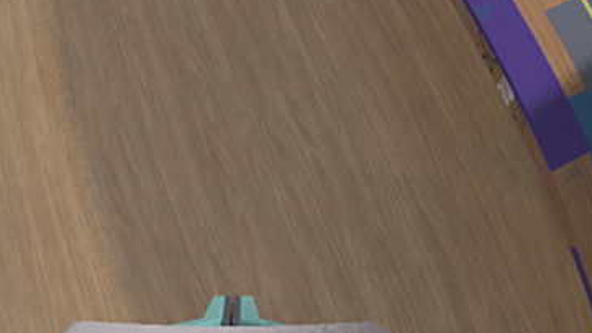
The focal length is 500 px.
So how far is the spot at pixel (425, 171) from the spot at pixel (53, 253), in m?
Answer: 0.848
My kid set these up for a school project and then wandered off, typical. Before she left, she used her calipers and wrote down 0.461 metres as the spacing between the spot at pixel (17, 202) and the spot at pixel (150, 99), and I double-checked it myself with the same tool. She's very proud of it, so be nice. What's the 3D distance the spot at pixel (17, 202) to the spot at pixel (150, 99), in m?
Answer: 0.461
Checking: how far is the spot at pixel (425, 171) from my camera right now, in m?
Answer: 0.872
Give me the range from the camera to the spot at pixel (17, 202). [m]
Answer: 1.115
